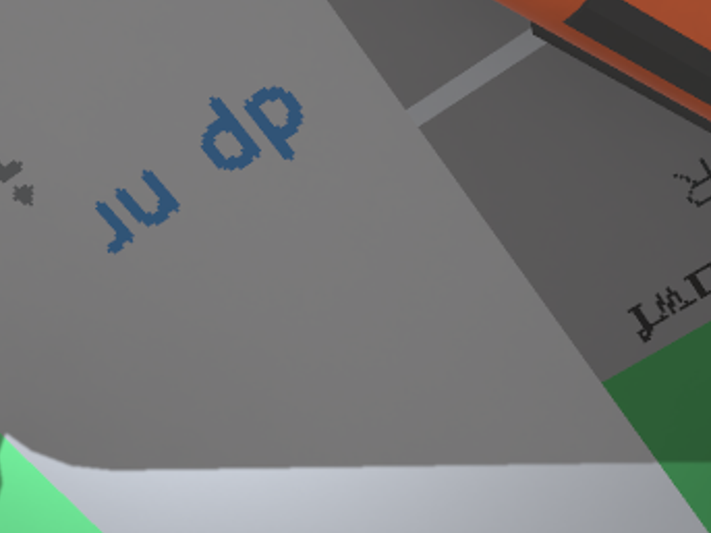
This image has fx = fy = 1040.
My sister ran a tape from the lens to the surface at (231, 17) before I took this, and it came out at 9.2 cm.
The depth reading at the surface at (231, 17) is 9.2 cm.
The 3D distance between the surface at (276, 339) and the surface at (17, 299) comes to 2.6 cm.
